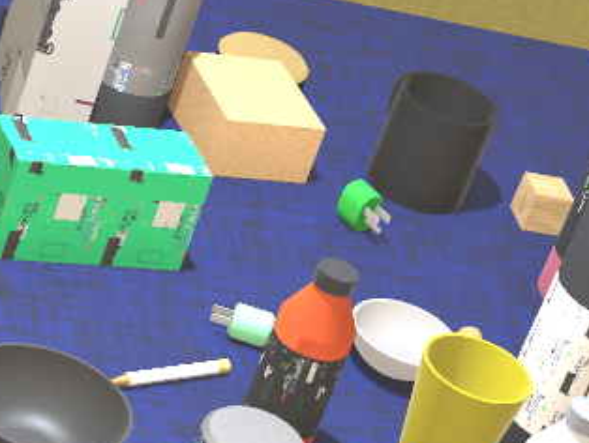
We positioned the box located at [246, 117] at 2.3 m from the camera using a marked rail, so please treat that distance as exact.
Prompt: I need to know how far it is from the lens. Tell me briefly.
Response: The box located at [246, 117] is at a depth of 2.3 m.

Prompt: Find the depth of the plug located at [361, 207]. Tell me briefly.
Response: The range from the camera to the plug located at [361, 207] is 2.3 m.

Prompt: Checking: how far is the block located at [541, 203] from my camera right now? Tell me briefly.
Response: The camera is separated from the block located at [541, 203] by 2.41 m.

